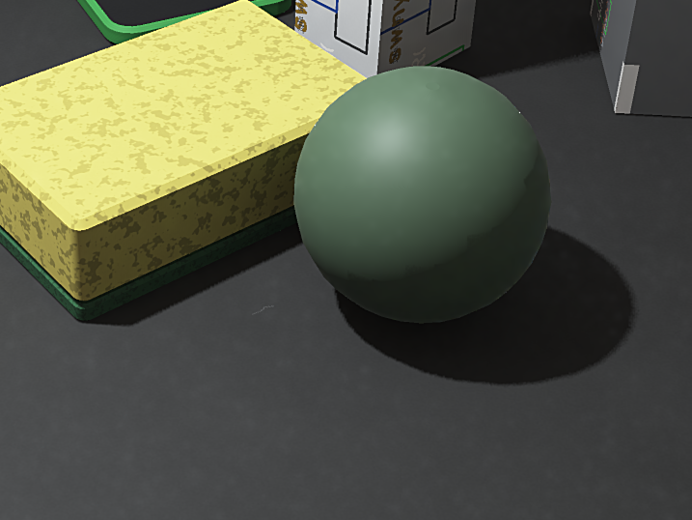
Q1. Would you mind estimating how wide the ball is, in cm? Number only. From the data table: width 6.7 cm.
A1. 6.7

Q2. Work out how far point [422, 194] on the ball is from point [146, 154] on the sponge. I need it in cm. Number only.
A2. 8.7

